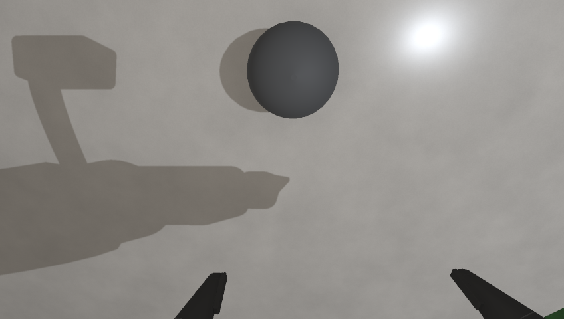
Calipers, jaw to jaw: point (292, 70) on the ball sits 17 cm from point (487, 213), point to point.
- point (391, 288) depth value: 20 cm
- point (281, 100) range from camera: 10 cm
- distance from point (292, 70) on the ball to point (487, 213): 17 cm
